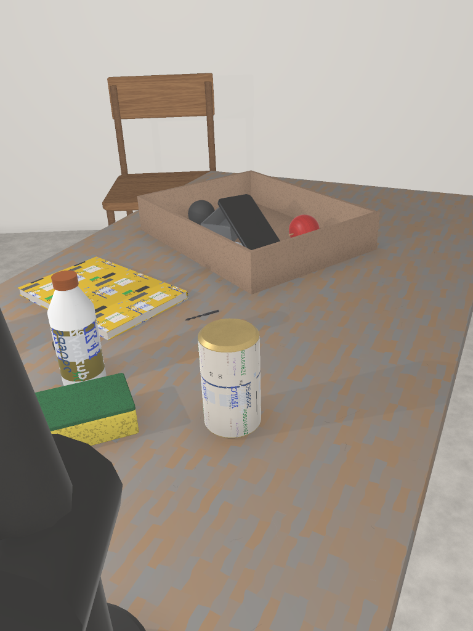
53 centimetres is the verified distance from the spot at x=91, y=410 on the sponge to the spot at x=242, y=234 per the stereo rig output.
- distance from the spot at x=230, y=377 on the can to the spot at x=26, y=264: 246.3 centimetres.
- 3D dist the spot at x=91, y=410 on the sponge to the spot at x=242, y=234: 53 centimetres.
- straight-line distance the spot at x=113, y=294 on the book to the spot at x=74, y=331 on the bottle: 25.3 centimetres.
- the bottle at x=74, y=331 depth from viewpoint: 68.9 centimetres.
